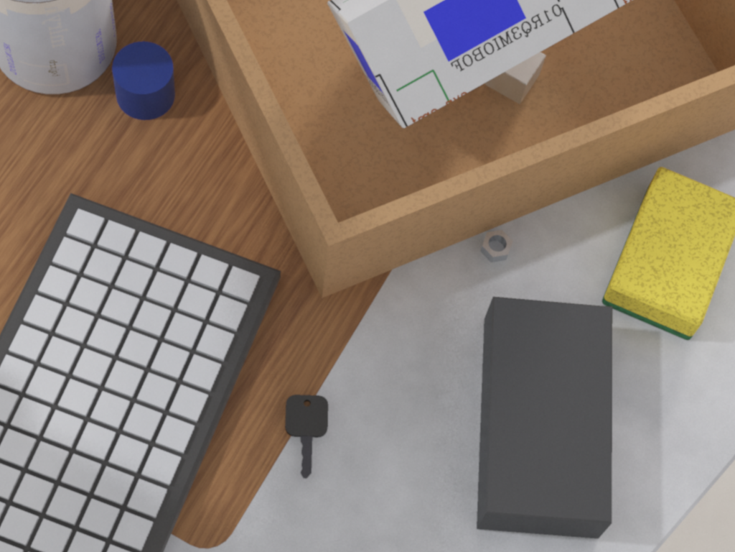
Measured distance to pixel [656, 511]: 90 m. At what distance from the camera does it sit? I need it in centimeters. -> Roughly 89.8 centimetres. The 90 m figure must have the wrong number or unit.
